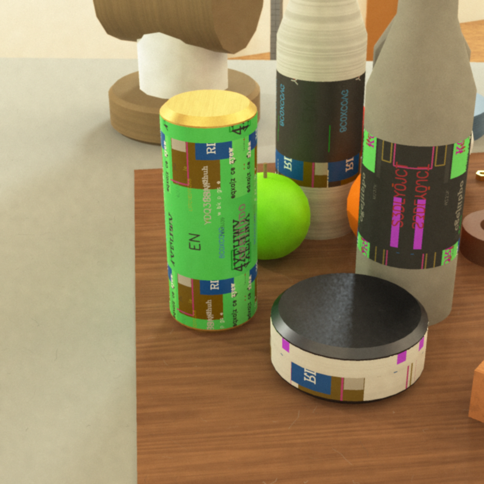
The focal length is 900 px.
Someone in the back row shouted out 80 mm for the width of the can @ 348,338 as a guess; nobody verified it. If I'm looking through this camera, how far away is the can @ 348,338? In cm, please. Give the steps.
Actual span ≈ 8.2 cm
Opposite edges: (270, 334), (426, 342)
Span in the image = √((426 - 270)² + (342 - 334)²) = 156 px
Depth = focal length × actual span / span in the image = 900 × 8.2 / 156 = 47.3 cm
